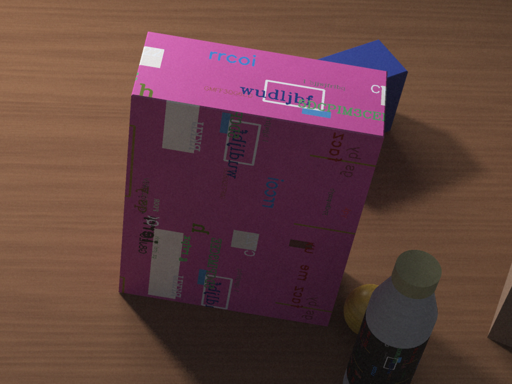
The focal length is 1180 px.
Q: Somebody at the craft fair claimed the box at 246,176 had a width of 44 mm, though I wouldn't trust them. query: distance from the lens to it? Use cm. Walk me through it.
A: Actual size ≈ 16.0 cm
Edge pixels: (127, 160), (365, 200)
Size in the image = sqrt((365 - 127)^2 + (200 - 160)^2) = 241 px
Depth = focal length * actual size / size in the image = 1180 * 16.0 / 241 = 78.3 cm
